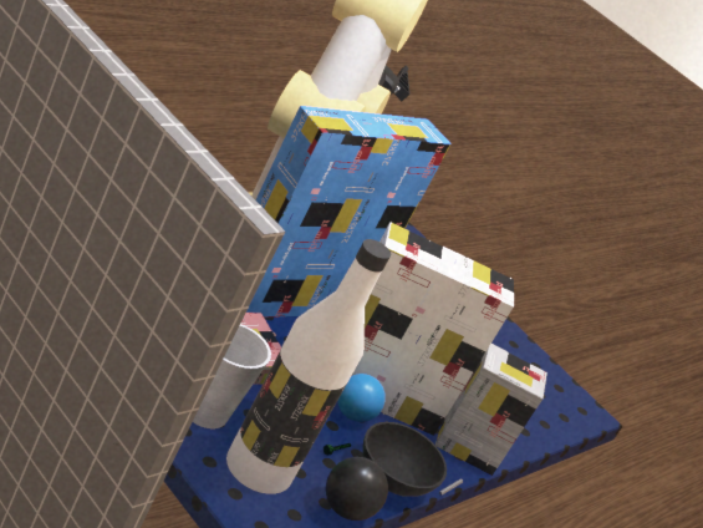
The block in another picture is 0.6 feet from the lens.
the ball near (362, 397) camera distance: 4.7 feet
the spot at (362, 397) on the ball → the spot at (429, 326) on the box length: 0.4 feet
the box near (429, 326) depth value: 4.7 feet
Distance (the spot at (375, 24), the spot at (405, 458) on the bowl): 1.8 feet
